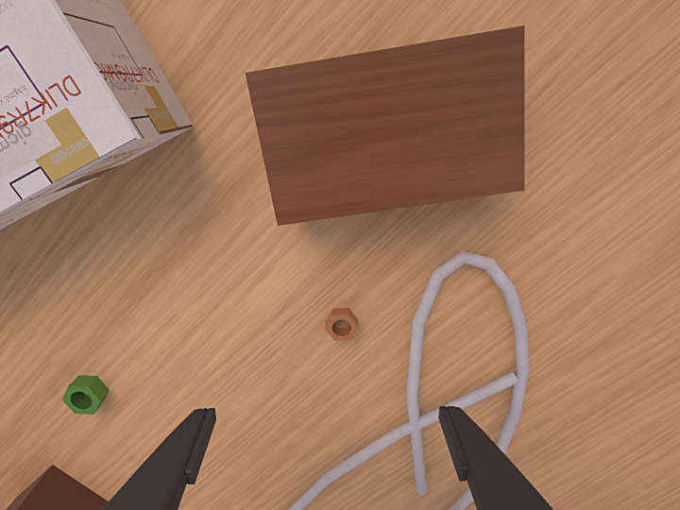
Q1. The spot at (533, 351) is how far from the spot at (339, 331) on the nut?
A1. Approximately 0.091 m

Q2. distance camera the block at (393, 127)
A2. Approximately 0.136 m

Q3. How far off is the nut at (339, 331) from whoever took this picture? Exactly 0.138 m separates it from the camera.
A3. 0.138 m

